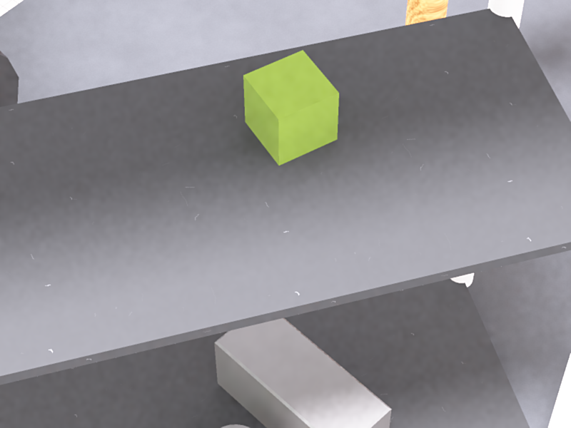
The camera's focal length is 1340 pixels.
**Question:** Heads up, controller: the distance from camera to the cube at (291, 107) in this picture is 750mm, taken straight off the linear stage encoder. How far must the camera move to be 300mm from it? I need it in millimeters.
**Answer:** 450mm

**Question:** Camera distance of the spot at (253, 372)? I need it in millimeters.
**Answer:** 959mm

